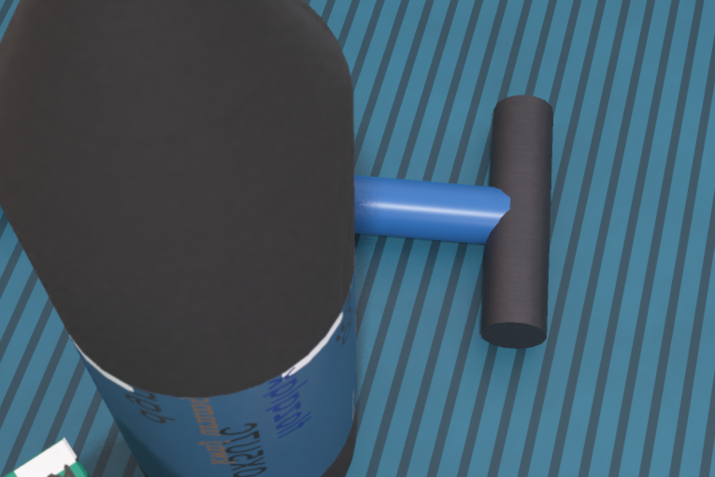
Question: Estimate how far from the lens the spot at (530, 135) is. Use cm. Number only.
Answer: 52.3

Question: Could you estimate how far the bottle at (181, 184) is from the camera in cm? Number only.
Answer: 25.1

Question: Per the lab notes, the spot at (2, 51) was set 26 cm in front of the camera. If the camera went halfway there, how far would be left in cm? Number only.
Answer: 13

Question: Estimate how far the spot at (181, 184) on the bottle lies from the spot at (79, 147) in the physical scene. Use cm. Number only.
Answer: 2.2

